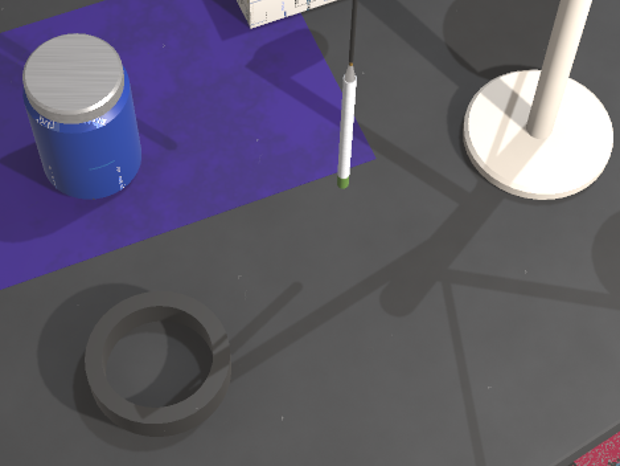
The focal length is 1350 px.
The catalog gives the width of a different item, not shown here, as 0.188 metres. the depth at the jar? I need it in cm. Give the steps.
Actual size ~ 7.1 cm
Endpoints: (33, 130), (132, 101)
Size in the image = sqrt((132 - 33)**2 + (130 - 101)**2) = 103 px
Depth = focal length * actual size / size in the image = 1350 * 7.1 / 103 = 93.1 cm
